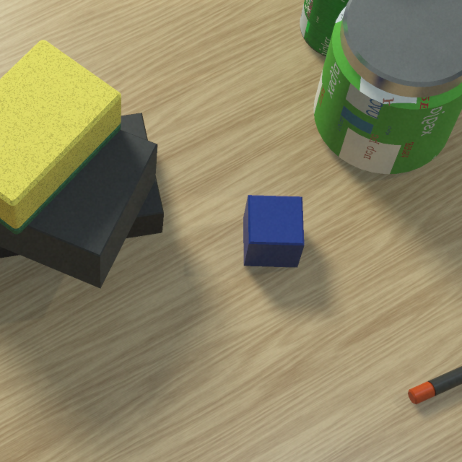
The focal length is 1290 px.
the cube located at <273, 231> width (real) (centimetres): 3.5
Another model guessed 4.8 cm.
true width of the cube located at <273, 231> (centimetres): 3.5
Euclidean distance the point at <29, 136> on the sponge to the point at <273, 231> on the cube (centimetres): 16.1
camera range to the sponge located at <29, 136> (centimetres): 70.4
